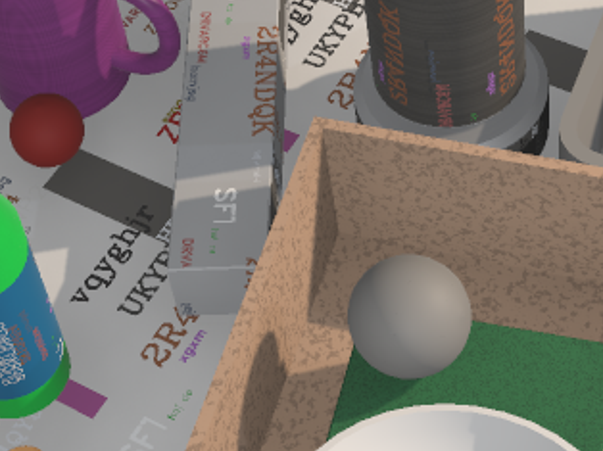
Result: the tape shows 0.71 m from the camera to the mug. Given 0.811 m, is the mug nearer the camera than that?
Yes.
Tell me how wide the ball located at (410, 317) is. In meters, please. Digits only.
0.038
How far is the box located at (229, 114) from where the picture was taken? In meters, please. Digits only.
0.707
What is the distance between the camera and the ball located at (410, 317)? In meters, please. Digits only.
0.589
